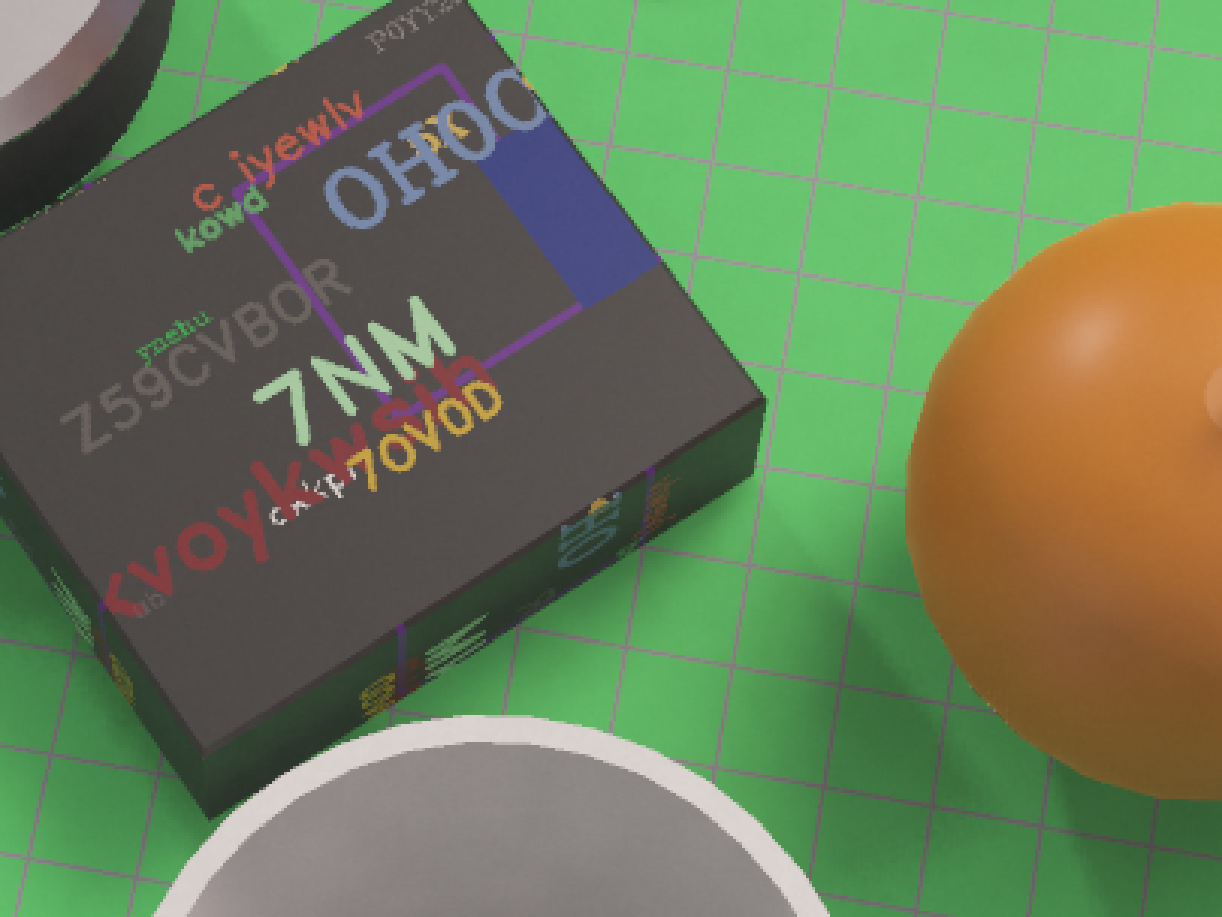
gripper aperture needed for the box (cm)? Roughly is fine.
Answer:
9 centimetres.
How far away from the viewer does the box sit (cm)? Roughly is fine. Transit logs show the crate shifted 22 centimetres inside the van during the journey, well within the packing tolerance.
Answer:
63 centimetres.
